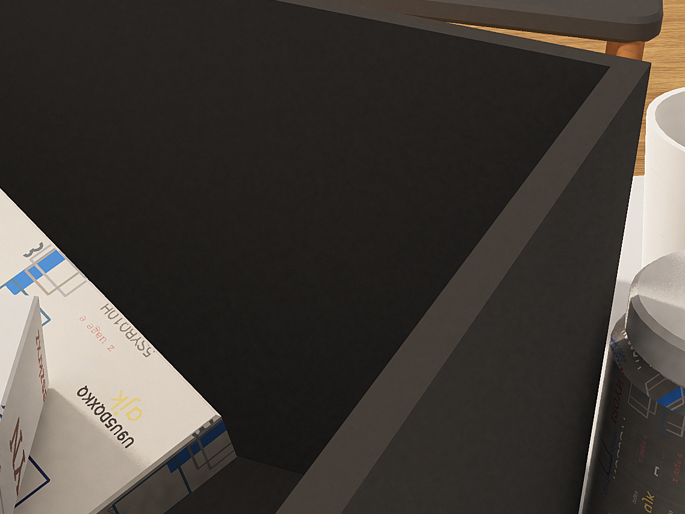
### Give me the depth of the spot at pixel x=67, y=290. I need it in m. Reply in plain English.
It's about 0.41 m away.

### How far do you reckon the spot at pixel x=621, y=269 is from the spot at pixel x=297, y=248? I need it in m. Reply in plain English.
Roughly 0.24 m.

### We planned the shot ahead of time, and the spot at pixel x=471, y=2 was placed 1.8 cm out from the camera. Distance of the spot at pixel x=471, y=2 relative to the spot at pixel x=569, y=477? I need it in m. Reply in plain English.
Roughly 1.327 m.

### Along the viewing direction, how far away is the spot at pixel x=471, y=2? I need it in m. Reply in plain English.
About 1.797 m, going by the photo. Is 1.8 cm a typo?

